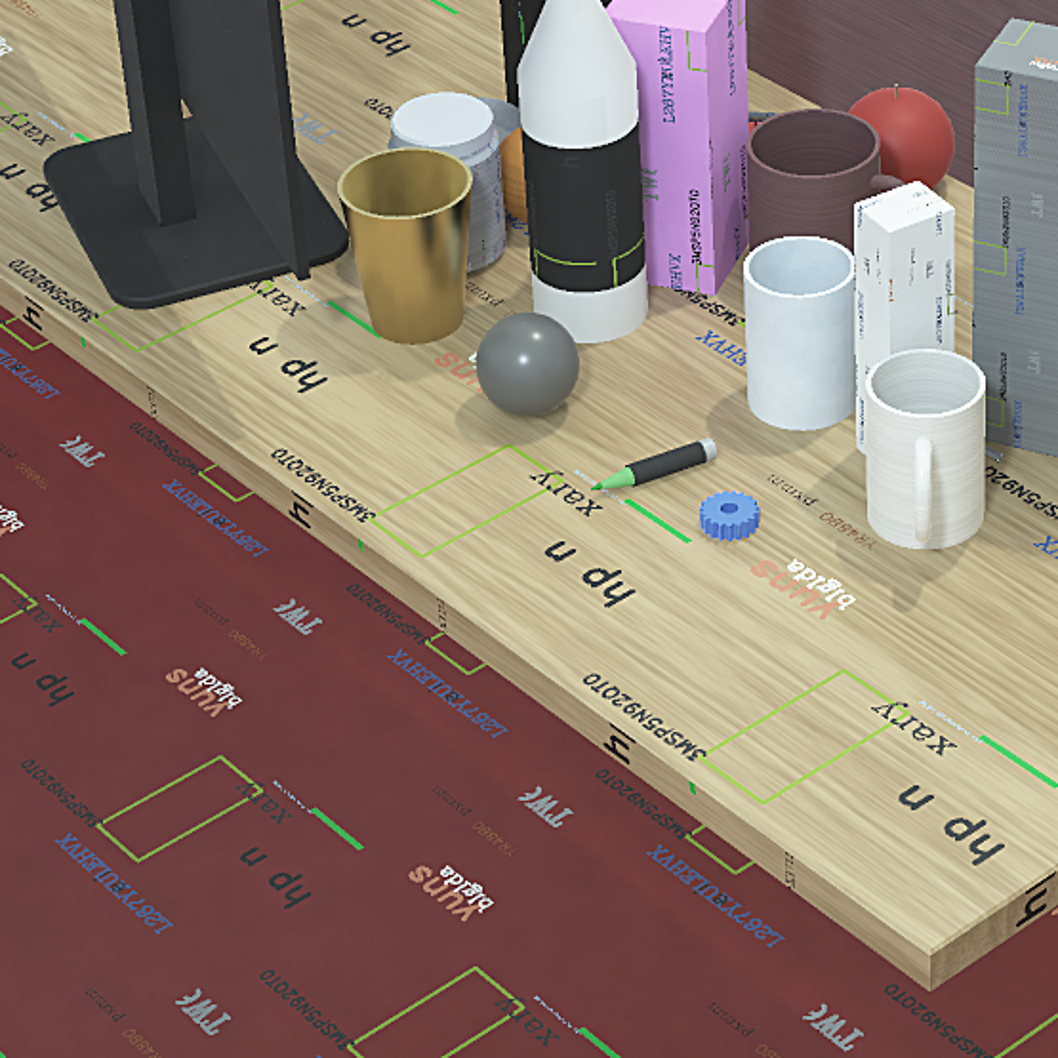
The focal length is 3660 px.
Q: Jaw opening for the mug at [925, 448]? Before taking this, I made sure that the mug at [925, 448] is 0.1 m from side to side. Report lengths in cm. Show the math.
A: True span: about 10.0 cm (as stated)
No estimate is needed, so the answer is 10.0 cm.
